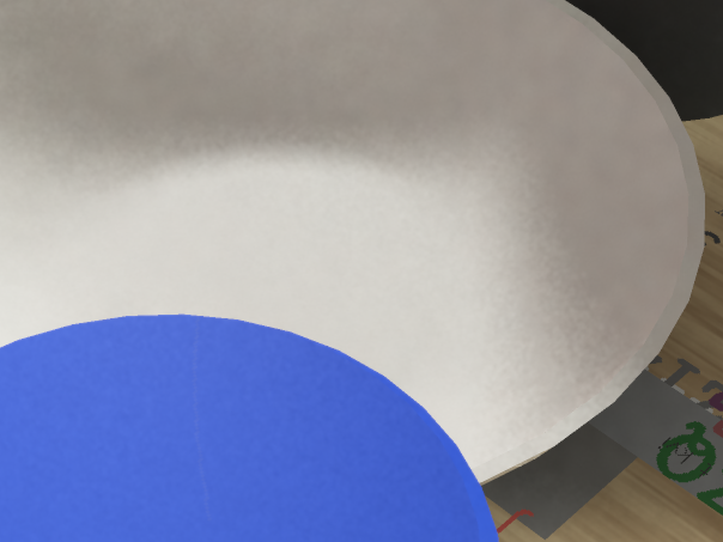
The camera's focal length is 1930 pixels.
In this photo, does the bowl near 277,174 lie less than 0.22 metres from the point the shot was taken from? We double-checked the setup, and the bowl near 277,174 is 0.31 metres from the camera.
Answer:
No
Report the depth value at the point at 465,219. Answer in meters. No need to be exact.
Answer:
0.3 metres
